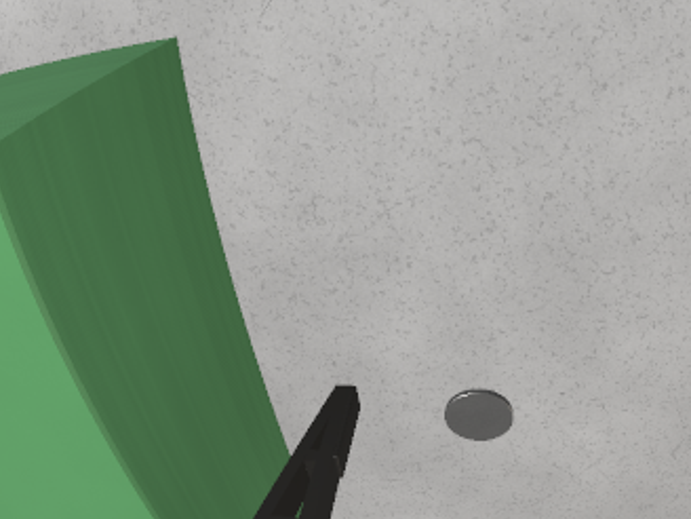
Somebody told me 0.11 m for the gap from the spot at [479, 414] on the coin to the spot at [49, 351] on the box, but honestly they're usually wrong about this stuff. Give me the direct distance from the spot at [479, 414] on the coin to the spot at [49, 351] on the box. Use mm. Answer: ~115 mm
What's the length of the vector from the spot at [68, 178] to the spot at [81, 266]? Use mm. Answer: ~15 mm
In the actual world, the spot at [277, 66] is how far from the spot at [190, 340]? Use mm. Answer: ~62 mm
